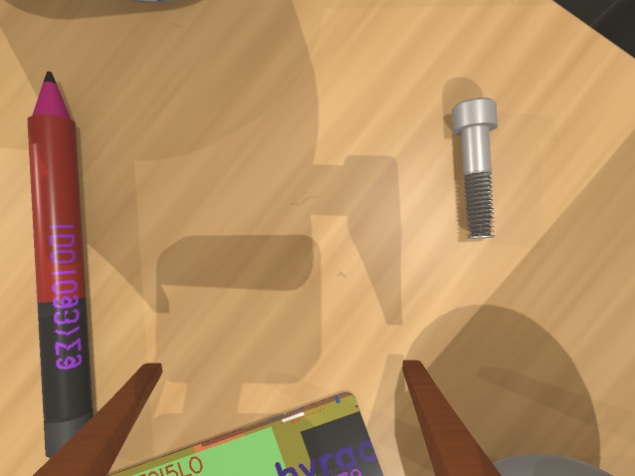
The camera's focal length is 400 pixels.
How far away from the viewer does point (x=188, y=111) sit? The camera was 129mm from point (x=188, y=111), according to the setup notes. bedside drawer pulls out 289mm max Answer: 129mm.
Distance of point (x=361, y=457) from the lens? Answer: 120mm.
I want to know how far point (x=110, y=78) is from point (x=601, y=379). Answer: 181mm.
